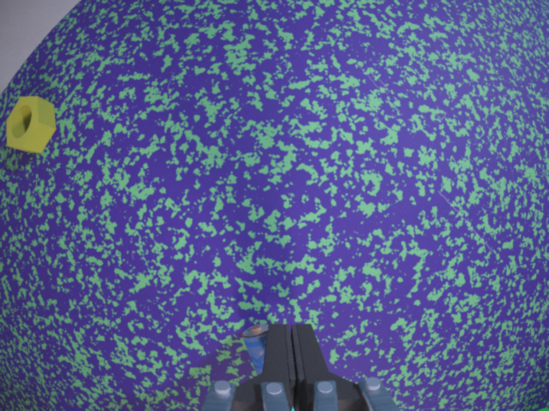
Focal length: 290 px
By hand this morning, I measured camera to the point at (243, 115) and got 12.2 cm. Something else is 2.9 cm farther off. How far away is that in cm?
15.1 cm.

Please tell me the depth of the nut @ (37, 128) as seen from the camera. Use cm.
10.9 cm.

